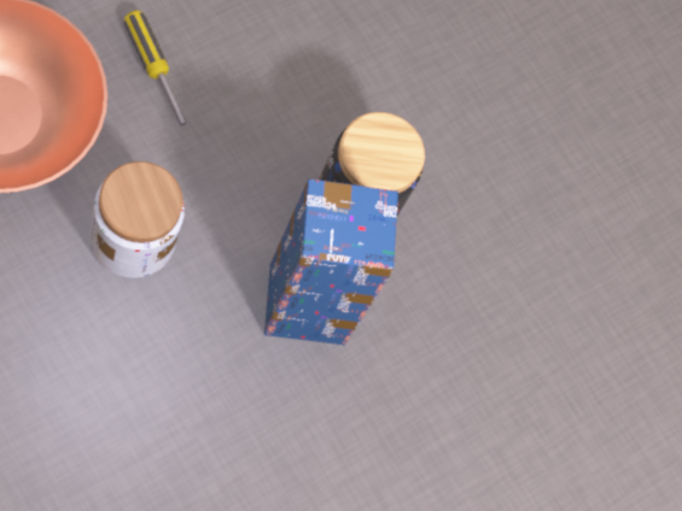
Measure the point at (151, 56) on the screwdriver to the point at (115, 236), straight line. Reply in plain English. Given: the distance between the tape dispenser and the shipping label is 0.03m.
My estimate is 0.21m.
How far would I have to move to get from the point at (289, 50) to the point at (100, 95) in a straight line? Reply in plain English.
The distance is about 0.2m.
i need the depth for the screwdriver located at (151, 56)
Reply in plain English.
Approximately 1.54m.
